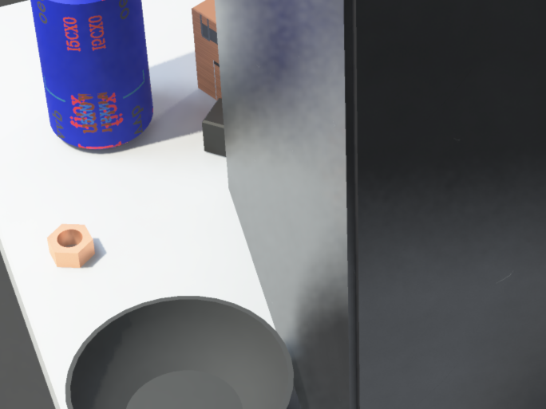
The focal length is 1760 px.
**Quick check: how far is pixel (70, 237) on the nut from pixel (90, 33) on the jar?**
5.2in.

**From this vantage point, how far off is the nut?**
44.3in.

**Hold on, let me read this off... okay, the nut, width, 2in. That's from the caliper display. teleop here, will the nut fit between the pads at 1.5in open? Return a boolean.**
False

